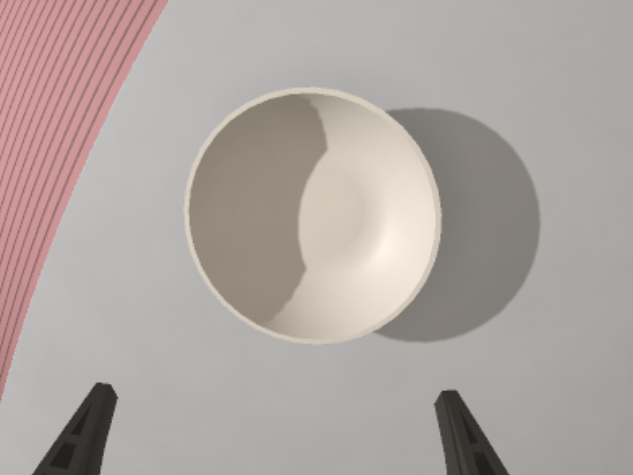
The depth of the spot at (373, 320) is 23.5 cm.
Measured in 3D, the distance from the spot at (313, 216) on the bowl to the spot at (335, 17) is 11.6 cm.
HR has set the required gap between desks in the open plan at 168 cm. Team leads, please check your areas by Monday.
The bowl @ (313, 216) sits 25.7 cm from the camera.
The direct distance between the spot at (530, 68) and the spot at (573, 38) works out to 3.6 cm.
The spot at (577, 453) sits 27 cm from the camera.
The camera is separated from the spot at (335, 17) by 22.9 cm.
